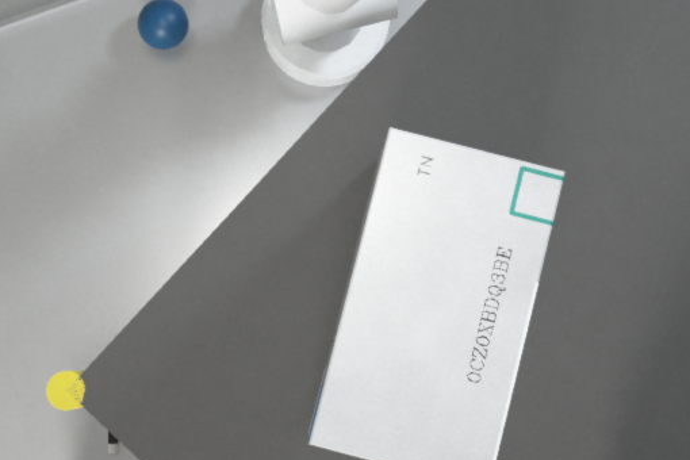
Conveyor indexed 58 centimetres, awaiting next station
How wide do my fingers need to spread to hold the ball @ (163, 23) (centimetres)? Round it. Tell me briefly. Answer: The width of the ball @ (163, 23) is 4 centimetres.
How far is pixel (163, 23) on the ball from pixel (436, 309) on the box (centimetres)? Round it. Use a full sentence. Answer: The direct distance between pixel (163, 23) on the ball and pixel (436, 309) on the box works out to 64 centimetres.
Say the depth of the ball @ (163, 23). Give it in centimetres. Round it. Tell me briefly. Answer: Measured from the camera, the ball @ (163, 23) is 110 centimetres away.
